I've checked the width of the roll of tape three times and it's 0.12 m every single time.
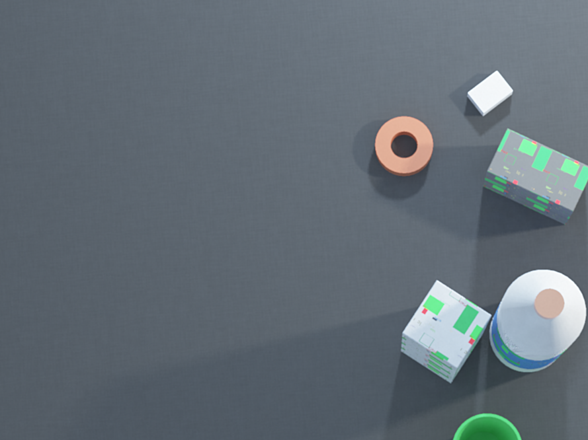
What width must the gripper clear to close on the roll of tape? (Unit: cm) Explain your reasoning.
Real span = 12.0 cm (as stated)
Answer: 12.0 cm
